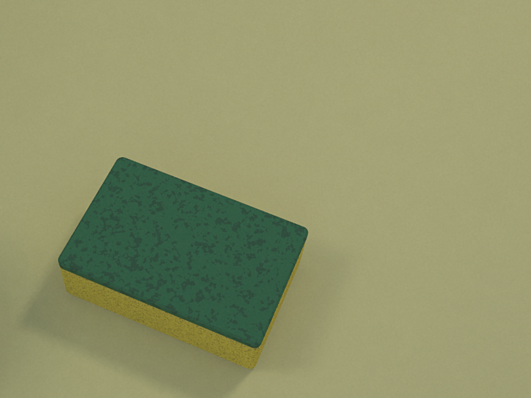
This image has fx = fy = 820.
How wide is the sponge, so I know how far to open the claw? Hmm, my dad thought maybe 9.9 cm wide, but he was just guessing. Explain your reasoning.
Distance from the camera ~ 41.2 cm
Edge pixels: (151, 327), (208, 190)
Apparent span = sqrt((208 - 151)**2 + (327 - 190)**2) = 148 px
True span = distance from the camera * apparent span / focal length = 41.2 * 148 / 820 = 7.4 cm
